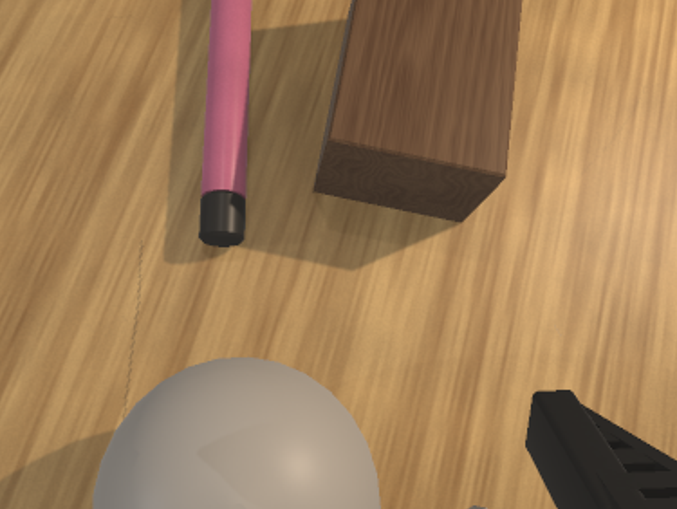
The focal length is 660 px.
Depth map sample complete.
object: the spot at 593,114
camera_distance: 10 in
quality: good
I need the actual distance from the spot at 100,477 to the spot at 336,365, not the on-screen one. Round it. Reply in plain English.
I get 3 in.
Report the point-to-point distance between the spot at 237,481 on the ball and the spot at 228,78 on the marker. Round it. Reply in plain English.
It comes to 5 in.
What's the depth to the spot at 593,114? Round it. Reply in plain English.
It's 10 in, as stated.
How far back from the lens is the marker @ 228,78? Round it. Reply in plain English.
It's 9 in away.
